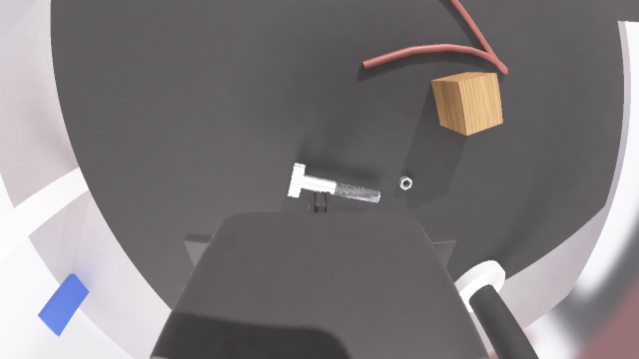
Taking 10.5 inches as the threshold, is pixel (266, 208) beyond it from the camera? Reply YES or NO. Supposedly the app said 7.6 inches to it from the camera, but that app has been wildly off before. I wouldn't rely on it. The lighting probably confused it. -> NO
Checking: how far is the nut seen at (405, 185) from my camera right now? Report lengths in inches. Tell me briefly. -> Maybe 7 inches.
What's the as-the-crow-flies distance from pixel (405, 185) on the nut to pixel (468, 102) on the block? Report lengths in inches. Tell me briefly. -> Roughly 3.3 inches.
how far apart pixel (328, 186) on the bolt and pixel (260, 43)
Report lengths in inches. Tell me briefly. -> About 4.4 inches, straight-line.
